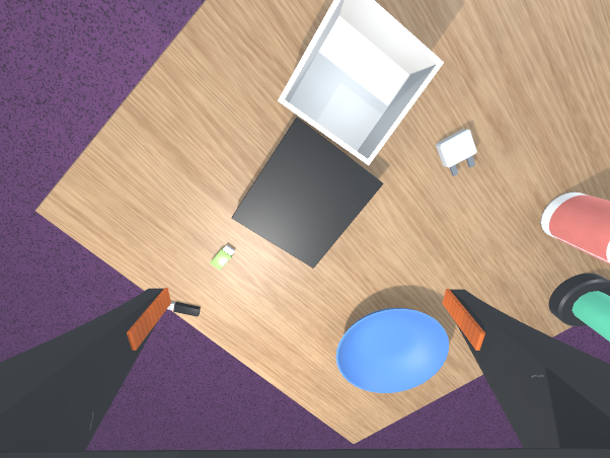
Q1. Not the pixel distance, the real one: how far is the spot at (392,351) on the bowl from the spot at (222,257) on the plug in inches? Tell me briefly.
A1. I'd say 12.9 inches.

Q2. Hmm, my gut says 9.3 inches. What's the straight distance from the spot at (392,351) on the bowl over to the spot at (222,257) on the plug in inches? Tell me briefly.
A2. Around 12.9 inches.

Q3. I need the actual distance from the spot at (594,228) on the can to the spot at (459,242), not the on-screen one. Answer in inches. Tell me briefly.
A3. About 5.4 inches, straight-line.

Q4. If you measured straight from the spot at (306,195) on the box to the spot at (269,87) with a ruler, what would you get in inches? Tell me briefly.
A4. About 5.1 inches, straight-line.

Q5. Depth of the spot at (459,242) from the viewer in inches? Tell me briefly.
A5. Approximately 14.8 inches.

